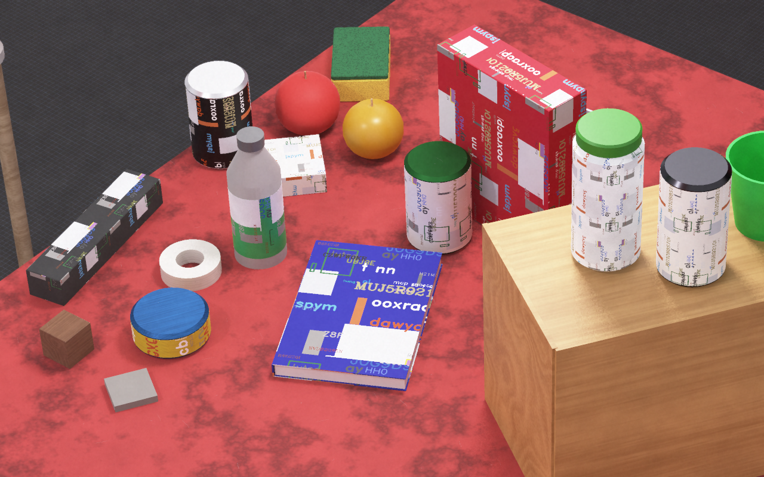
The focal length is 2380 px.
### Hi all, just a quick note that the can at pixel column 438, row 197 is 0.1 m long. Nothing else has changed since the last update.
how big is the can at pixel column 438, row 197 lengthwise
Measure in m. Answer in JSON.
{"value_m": 0.1}

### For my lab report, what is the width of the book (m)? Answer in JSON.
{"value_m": 0.12}

